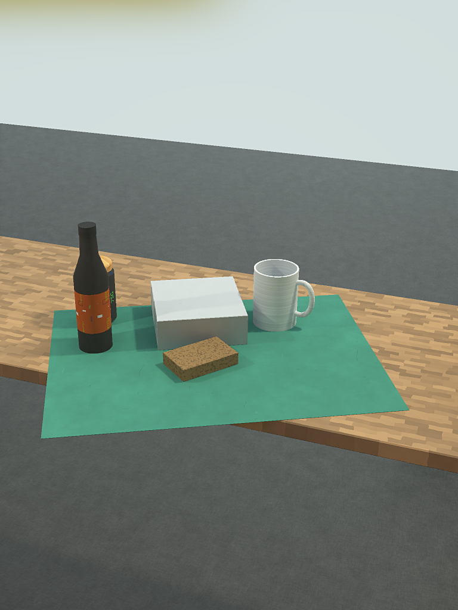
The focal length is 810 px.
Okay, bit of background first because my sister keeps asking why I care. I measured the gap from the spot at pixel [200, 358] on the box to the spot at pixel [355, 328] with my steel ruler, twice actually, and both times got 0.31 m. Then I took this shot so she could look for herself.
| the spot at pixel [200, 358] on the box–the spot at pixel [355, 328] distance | 0.31 m |
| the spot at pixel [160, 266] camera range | 1.68 m |
